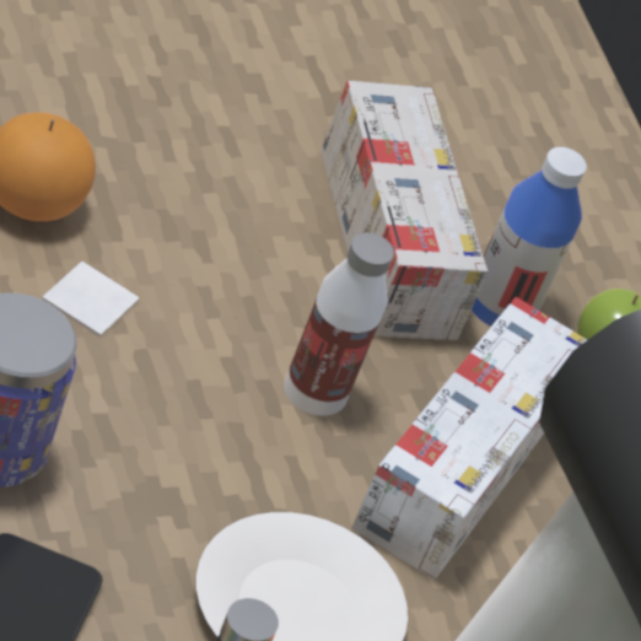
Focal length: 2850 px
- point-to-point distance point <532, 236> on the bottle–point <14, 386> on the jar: 0.4 metres
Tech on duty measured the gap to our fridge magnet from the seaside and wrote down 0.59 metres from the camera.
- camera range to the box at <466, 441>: 2 metres
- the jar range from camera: 1.8 metres
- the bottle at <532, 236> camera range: 2.1 metres
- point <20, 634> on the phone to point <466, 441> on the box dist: 0.3 metres
